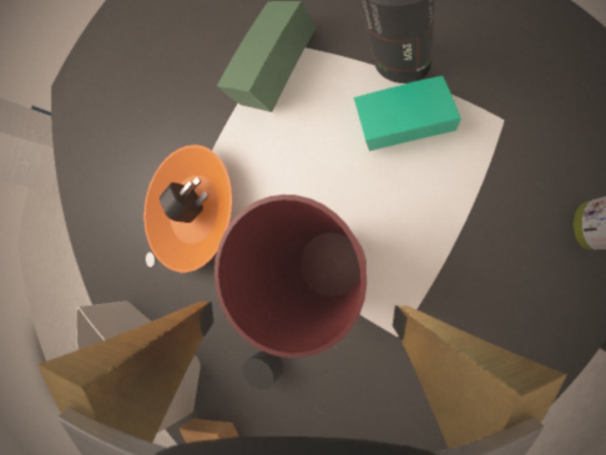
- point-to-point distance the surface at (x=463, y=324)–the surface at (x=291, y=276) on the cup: 15.9 centimetres
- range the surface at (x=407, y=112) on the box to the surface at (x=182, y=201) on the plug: 23.2 centimetres
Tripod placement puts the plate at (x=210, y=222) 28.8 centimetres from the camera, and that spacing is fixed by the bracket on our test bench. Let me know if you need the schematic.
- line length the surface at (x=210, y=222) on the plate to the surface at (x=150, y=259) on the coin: 12.4 centimetres
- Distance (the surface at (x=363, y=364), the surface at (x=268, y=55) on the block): 30.9 centimetres
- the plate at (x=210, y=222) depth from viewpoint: 28.8 centimetres
